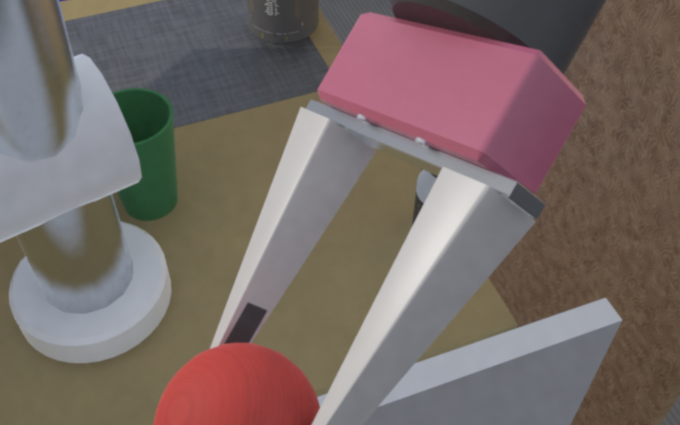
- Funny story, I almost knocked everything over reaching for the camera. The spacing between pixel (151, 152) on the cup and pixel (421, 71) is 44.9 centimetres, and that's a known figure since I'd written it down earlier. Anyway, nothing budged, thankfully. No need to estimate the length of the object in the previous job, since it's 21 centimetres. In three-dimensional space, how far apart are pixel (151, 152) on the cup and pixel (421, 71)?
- 44.9 centimetres
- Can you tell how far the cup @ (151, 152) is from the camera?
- 68.5 centimetres
